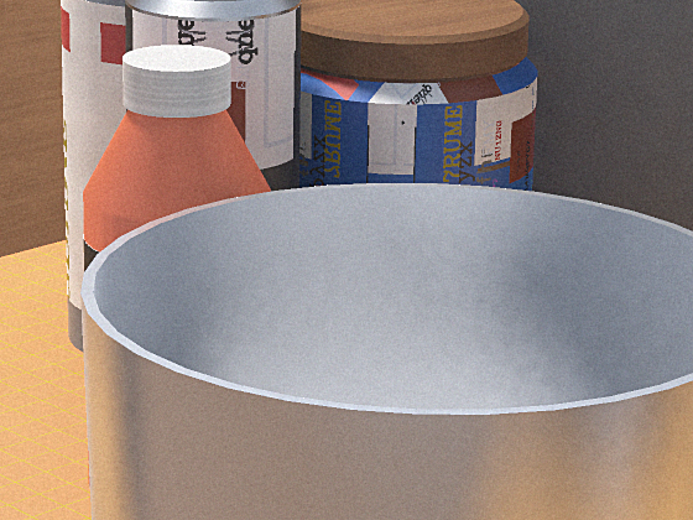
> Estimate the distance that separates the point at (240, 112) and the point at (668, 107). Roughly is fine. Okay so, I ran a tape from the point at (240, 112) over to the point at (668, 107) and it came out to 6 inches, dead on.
6 inches, going by the figure you gave.
